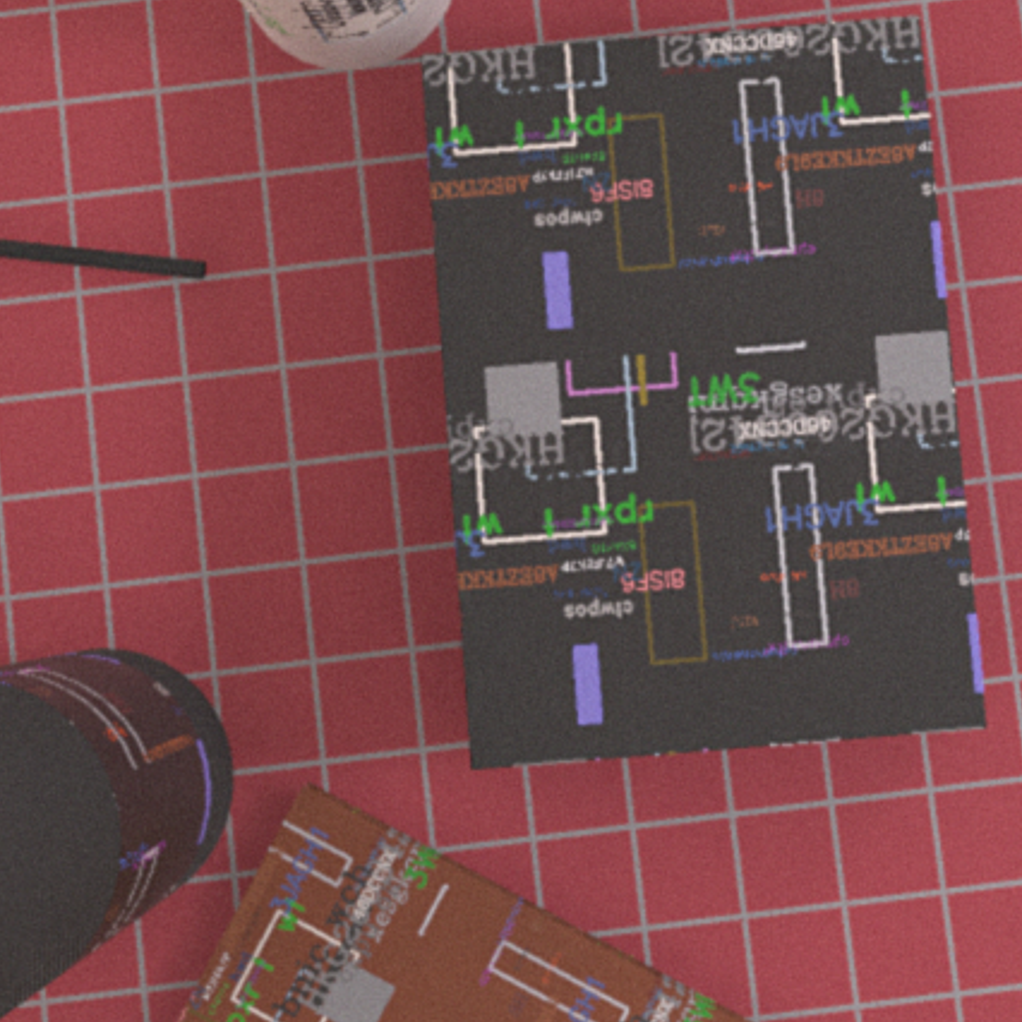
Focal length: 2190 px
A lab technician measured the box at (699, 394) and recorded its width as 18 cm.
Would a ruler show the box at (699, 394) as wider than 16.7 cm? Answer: yes
